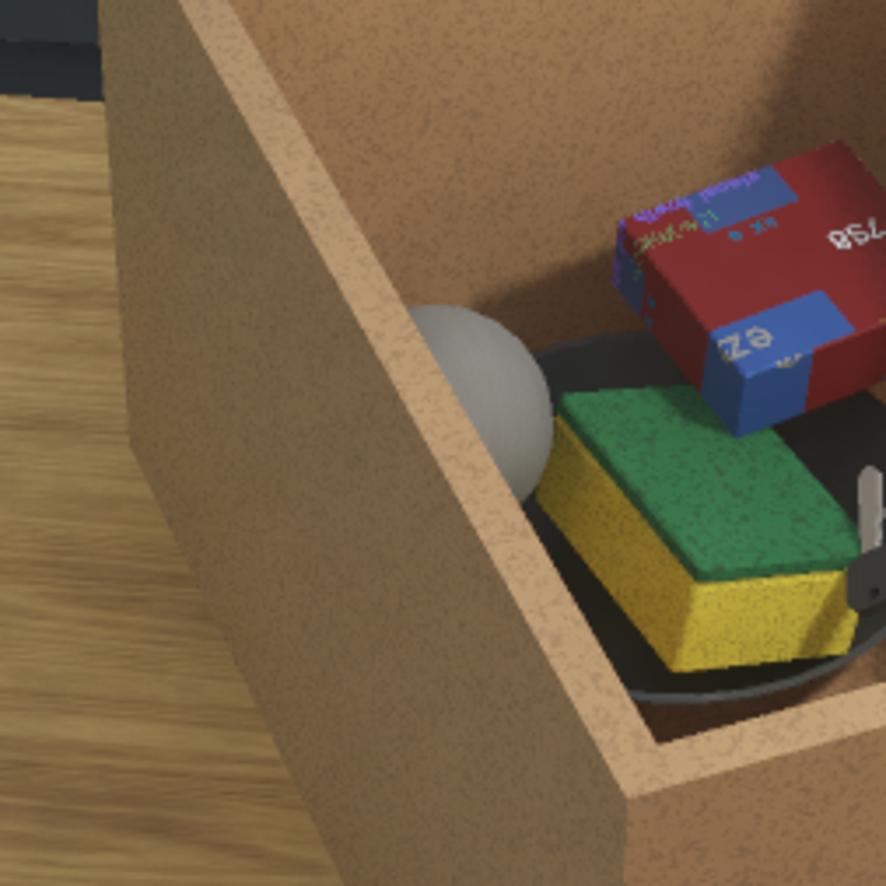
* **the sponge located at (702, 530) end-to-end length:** 0.099 m
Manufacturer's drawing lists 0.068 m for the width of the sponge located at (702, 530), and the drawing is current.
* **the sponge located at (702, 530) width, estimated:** 0.068 m
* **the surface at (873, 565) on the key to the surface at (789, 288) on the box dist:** 0.095 m
